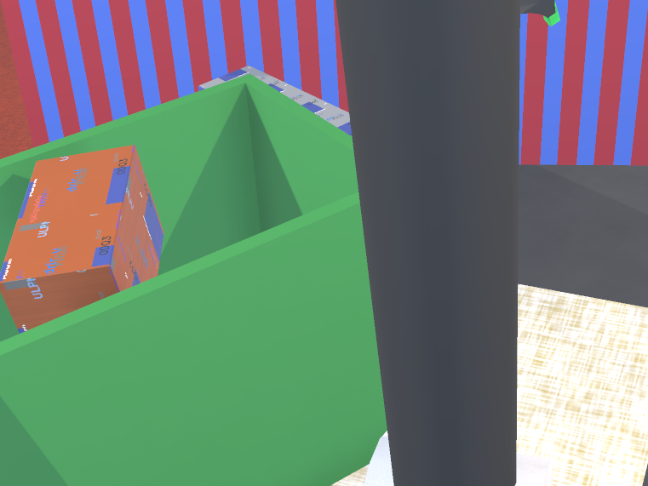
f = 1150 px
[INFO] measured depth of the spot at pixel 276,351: 71.6 centimetres
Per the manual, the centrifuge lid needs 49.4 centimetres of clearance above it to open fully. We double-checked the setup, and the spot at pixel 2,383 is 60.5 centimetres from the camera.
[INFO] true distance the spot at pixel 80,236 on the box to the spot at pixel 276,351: 14 centimetres
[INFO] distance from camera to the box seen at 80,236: 67.8 centimetres
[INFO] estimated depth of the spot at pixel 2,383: 60.5 centimetres
